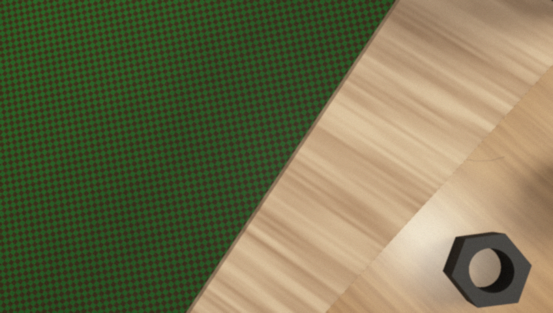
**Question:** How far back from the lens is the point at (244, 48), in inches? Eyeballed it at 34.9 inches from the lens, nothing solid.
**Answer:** around 38.9 inches

